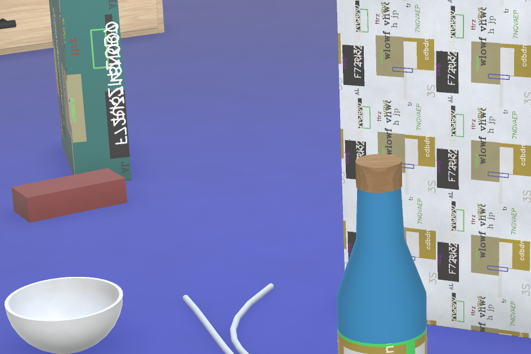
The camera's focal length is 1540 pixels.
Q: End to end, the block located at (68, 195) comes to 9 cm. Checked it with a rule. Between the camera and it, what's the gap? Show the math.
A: True span = 9.0 cm, as given
Edges: (13, 206), (125, 184)
Span in pixels = √((125 − 13)² + (206 − 184)²) = 114 px
Distance = focal length × true span / span in pixels = 1540 × 9.0 / 114 = 121.6 cm
